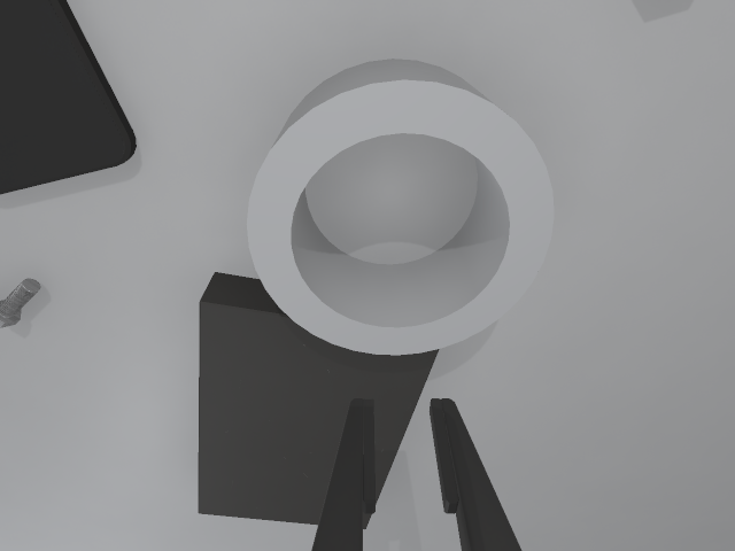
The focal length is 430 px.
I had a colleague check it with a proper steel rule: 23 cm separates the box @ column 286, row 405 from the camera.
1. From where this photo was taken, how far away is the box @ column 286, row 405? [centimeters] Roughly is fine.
You said it's 23 cm.
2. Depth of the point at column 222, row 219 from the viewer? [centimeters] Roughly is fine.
It's 20 cm away.
